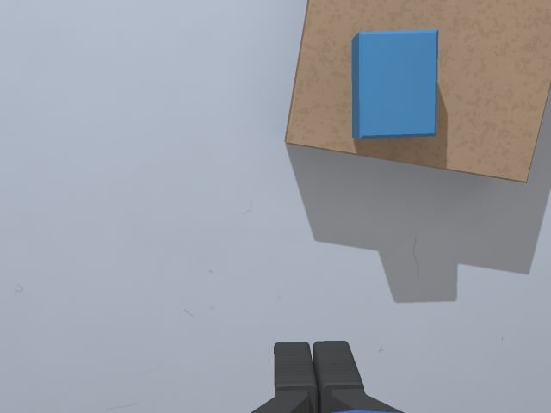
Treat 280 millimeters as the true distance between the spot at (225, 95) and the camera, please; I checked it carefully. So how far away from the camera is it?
280 millimeters

